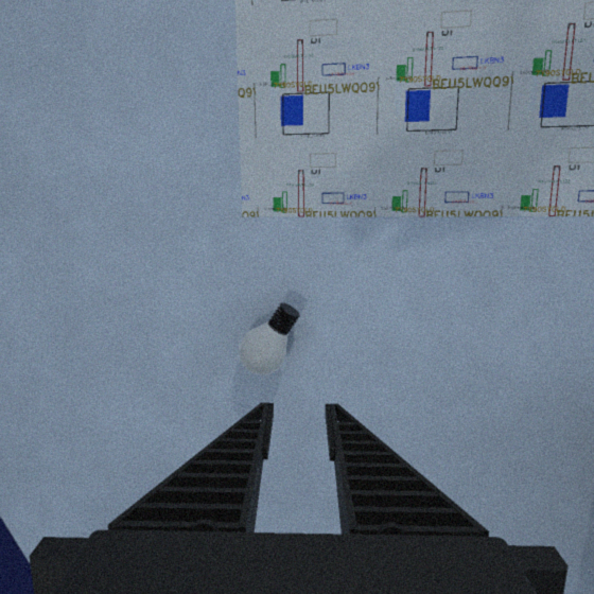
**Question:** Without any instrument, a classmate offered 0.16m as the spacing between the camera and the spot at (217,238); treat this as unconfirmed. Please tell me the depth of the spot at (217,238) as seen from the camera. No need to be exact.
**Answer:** 0.29m

